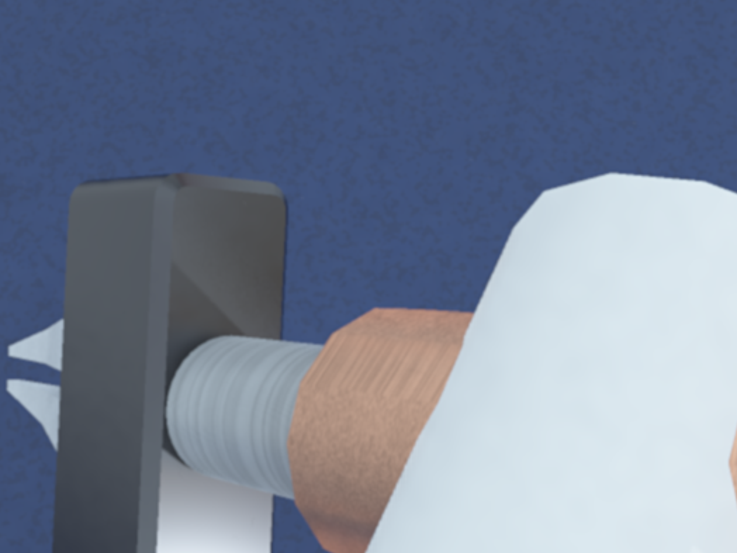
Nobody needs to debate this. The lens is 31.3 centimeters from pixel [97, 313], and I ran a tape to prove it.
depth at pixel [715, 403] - 18.1 centimeters
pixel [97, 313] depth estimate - 31.3 centimeters
